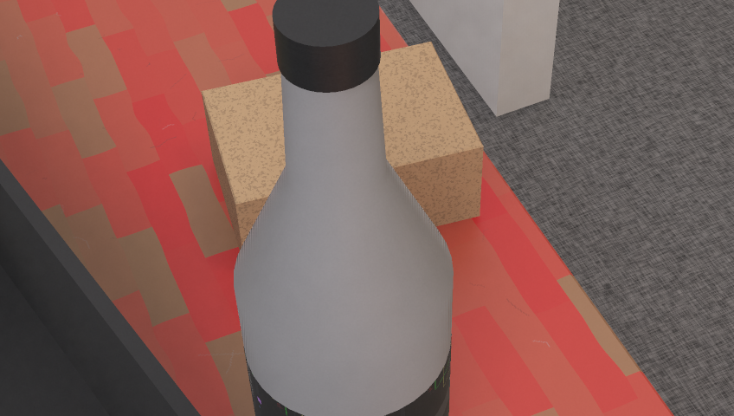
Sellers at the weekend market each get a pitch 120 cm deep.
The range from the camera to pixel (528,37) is 189 cm.
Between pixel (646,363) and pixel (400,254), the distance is 132.4 cm.
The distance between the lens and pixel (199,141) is 75.4 cm.
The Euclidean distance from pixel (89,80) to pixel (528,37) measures 118.3 cm.
